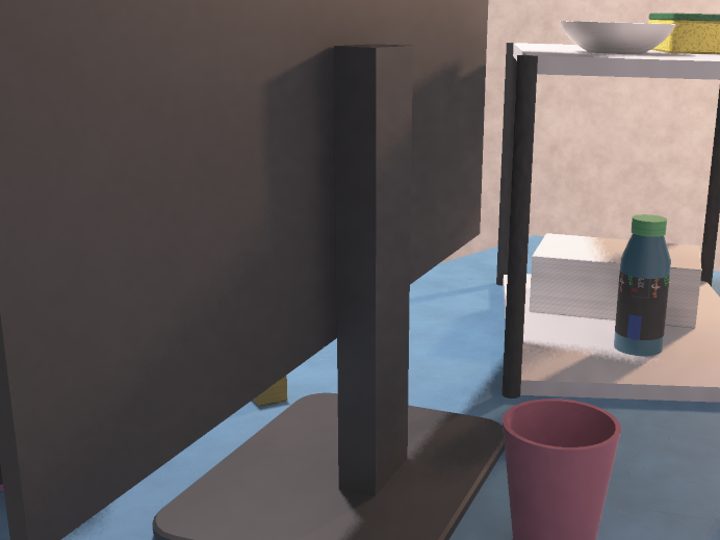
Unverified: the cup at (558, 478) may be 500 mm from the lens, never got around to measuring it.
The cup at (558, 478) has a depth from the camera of 475 mm.
